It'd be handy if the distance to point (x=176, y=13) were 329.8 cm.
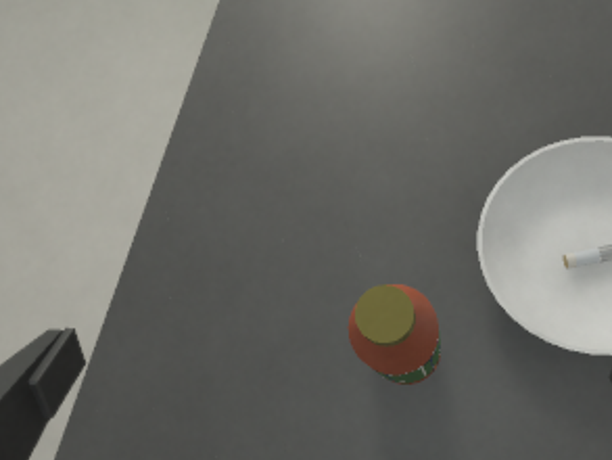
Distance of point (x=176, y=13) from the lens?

The camera is 182.9 cm from point (x=176, y=13).

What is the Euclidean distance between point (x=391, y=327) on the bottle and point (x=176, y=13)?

Close to 178.7 cm.

